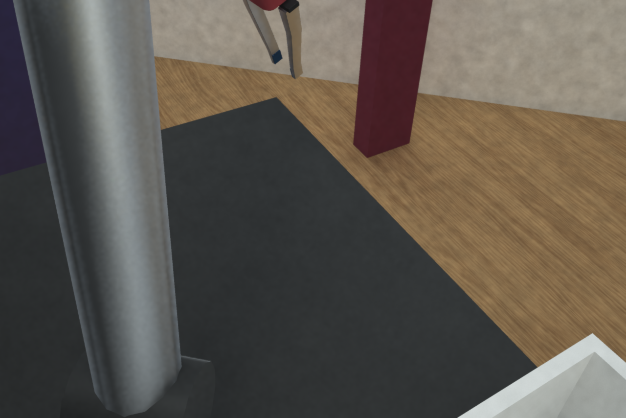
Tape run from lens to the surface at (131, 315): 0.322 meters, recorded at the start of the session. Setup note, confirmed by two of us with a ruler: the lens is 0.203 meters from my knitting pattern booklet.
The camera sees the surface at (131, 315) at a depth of 0.322 meters.
